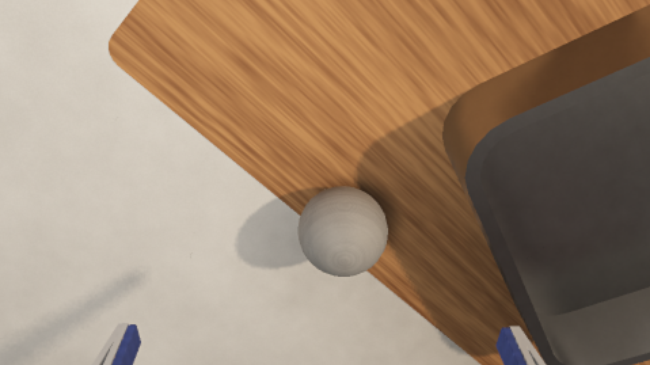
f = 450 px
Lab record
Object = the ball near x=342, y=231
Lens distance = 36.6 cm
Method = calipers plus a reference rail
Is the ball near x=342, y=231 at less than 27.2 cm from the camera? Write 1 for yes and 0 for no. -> 0
